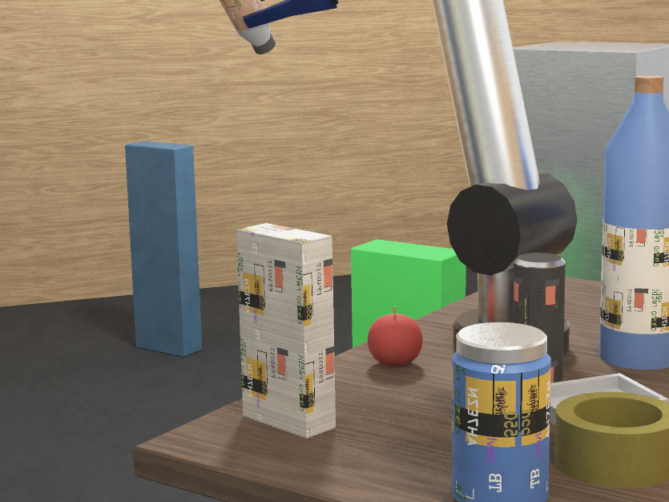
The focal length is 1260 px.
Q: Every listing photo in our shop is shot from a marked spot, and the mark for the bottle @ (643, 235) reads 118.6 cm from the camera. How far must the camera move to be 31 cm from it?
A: 87.6 cm
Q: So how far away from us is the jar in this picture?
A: approx. 87.5 cm
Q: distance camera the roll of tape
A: approx. 93.6 cm
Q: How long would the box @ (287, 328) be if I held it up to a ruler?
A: approx. 17.3 cm
